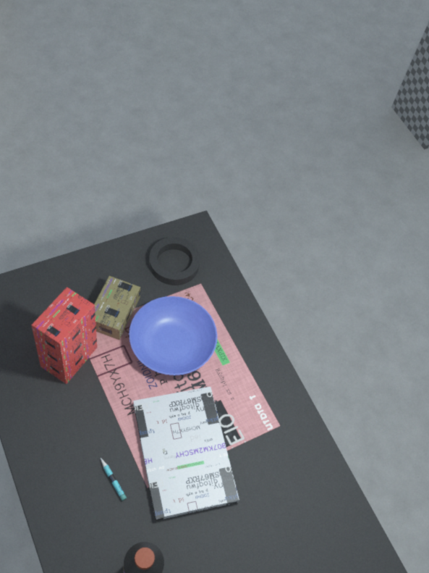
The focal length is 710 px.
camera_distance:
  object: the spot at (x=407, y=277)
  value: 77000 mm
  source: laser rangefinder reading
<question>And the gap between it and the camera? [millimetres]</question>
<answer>About 2391 mm, going by the photo. Is 77000 mm a typo?</answer>
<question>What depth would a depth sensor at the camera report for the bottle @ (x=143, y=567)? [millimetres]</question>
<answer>1104 mm</answer>
